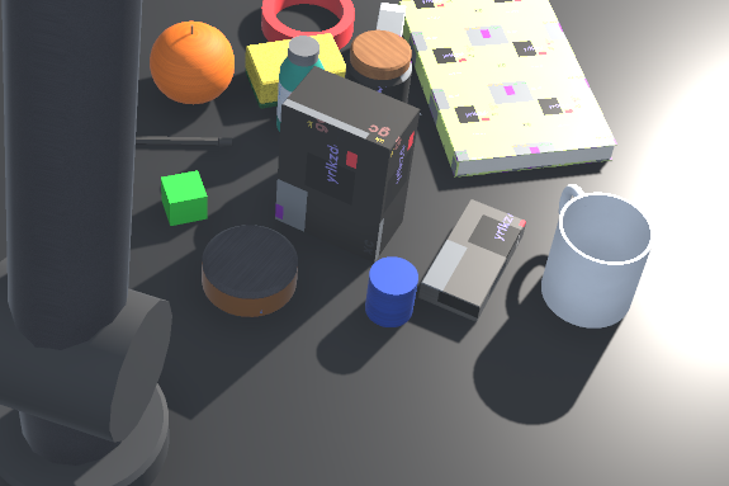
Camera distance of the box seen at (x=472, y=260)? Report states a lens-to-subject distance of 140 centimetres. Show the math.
Depth ≈ 140.0 cm (from the question)
There's nothing to calculate: the depth is 140.0 cm.
